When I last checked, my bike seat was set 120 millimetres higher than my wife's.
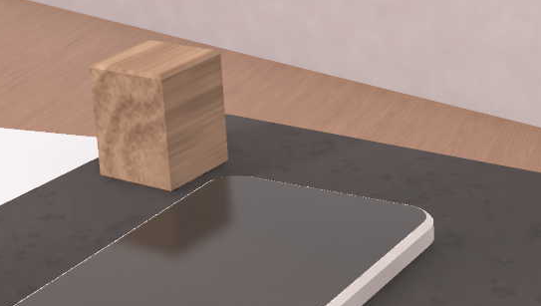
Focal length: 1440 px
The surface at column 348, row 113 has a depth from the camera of 3319 millimetres.
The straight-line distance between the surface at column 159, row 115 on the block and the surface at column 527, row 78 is 2772 millimetres.
